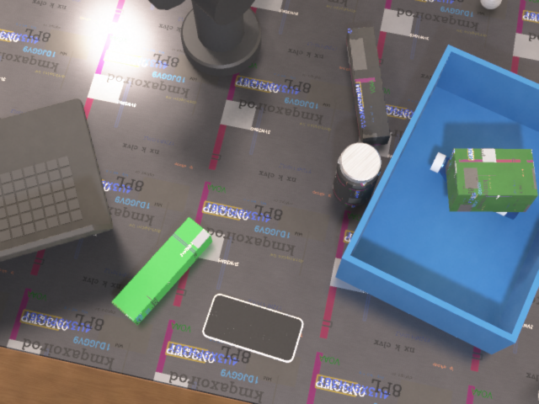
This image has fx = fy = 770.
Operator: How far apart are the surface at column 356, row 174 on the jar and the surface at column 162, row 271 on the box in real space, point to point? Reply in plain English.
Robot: approx 323 millimeters
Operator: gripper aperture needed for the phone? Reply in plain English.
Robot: Approximately 68 millimeters.
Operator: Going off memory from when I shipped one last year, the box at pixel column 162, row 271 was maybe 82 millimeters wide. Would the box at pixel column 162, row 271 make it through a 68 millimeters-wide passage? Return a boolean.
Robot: true
